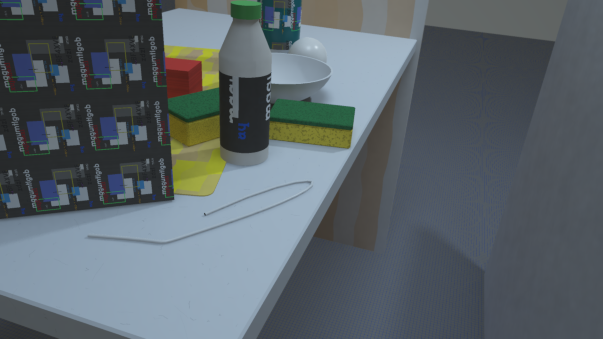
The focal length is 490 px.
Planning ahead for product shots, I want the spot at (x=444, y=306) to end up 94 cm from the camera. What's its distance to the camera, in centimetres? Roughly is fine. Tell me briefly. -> Roughly 127 cm.
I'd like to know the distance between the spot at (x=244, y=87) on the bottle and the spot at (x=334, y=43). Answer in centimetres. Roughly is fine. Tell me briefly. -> Close to 63 cm.
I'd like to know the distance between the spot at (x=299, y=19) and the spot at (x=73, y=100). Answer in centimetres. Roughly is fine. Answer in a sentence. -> It's about 51 cm.
